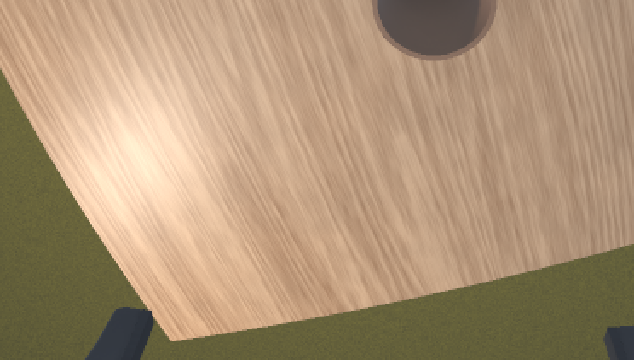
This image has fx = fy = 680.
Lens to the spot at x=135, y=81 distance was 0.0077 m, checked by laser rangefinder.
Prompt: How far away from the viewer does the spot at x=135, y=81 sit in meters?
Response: 0.0077 m can't be right. It looks like about 0.489 m.

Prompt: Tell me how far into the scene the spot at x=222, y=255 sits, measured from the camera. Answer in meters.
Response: ~0.575 m

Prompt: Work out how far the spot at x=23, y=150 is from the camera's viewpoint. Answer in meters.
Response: ~1.681 m

